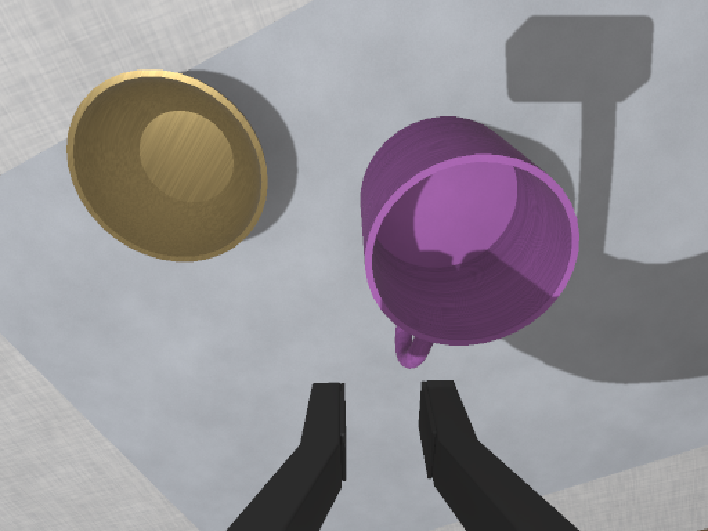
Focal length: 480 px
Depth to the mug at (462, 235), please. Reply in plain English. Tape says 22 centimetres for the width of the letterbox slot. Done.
Looks like 28.3 centimetres.

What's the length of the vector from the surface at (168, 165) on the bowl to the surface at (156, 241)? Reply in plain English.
4.2 centimetres or so.

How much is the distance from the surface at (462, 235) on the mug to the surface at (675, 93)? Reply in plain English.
It comes to 13 centimetres.

